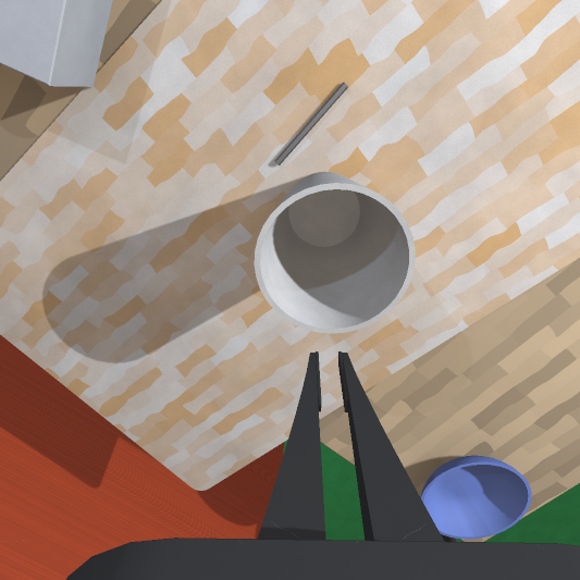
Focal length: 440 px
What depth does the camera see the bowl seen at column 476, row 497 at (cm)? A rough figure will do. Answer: around 43cm
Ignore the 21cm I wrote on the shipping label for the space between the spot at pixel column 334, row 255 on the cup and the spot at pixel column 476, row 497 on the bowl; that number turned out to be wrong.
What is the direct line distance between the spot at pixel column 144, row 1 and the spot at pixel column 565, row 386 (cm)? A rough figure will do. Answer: around 43cm
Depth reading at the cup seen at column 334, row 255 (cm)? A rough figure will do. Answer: around 31cm
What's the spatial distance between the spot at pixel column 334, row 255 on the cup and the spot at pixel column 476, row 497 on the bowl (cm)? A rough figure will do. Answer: around 30cm
